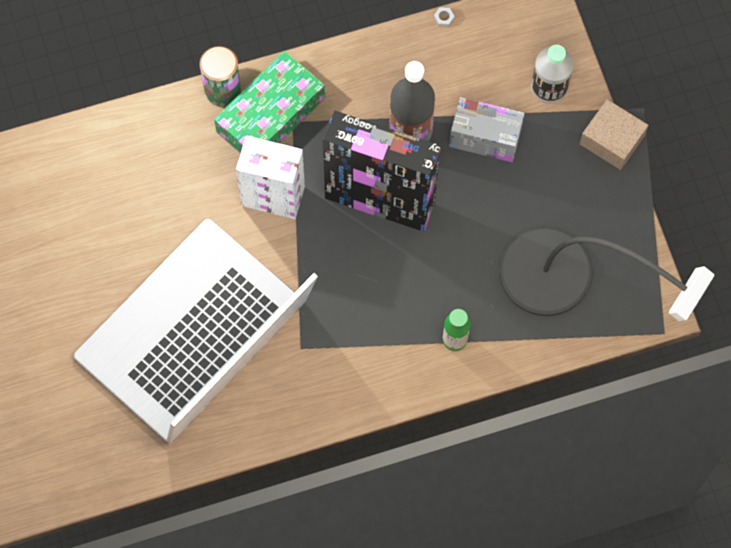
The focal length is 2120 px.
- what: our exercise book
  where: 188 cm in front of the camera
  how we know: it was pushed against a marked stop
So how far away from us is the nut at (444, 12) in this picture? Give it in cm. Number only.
384
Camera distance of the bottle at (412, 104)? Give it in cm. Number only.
356
